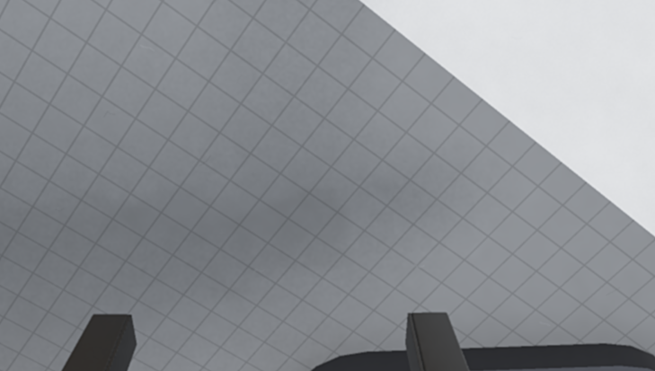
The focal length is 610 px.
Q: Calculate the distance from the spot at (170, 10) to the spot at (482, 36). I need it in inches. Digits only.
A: 4
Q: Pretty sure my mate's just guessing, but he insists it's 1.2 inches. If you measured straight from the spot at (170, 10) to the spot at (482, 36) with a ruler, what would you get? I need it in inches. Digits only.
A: 4
